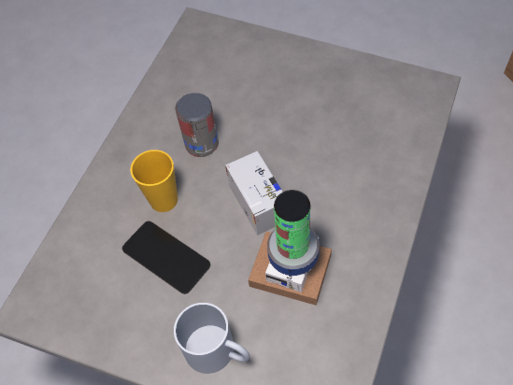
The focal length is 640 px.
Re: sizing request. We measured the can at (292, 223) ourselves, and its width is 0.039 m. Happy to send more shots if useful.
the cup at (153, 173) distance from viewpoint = 0.9 m
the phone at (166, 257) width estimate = 0.057 m
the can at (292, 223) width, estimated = 0.039 m
